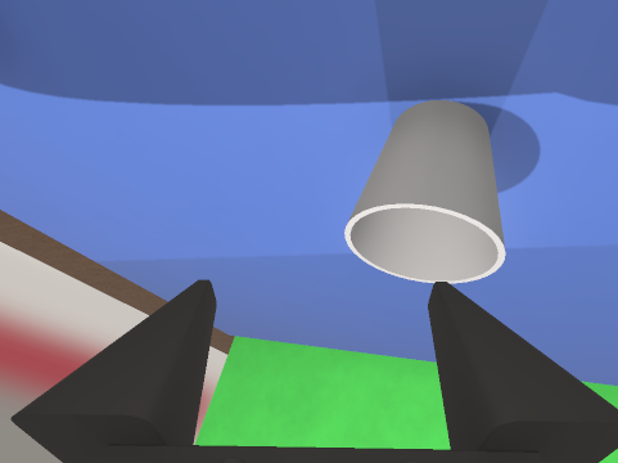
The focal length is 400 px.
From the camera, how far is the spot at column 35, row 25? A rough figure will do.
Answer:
25 cm
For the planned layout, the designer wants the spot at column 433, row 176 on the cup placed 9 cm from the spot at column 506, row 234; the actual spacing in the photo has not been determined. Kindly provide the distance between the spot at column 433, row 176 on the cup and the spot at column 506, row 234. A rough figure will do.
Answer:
15 cm
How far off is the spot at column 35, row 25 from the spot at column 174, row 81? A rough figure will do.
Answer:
9 cm
